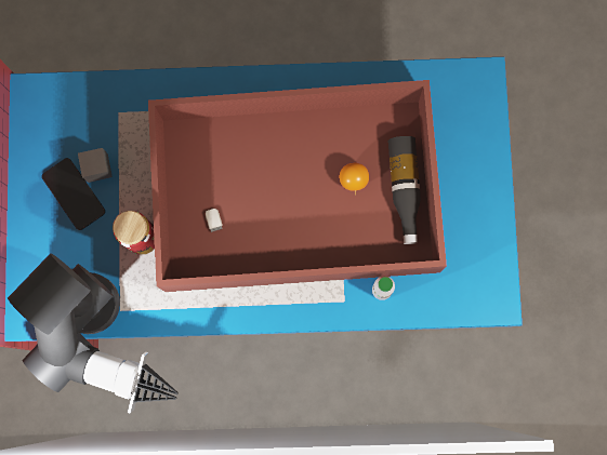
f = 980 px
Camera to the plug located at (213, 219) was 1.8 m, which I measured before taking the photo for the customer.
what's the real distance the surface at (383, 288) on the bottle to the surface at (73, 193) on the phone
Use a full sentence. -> The Euclidean distance from the surface at (383, 288) on the bottle to the surface at (73, 193) on the phone measures 0.6 m.
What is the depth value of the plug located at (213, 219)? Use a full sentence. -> The plug located at (213, 219) has a depth from the camera of 1.8 m.
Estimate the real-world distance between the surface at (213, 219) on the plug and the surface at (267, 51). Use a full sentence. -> The Euclidean distance from the surface at (213, 219) on the plug to the surface at (267, 51) measures 0.97 m.
